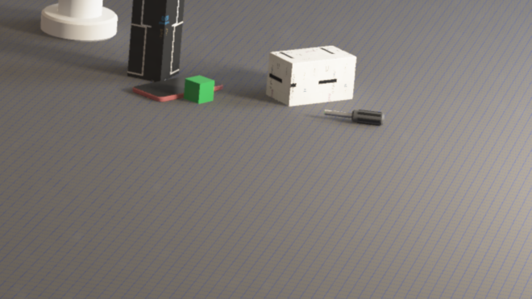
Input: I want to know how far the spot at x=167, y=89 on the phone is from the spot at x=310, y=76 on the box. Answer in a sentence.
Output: A string stretched from the spot at x=167, y=89 on the phone to the spot at x=310, y=76 on the box would measure 0.24 metres.
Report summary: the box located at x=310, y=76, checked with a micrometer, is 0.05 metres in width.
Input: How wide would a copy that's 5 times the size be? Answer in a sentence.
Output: Going by the figure you gave, it's 0.25 metres.
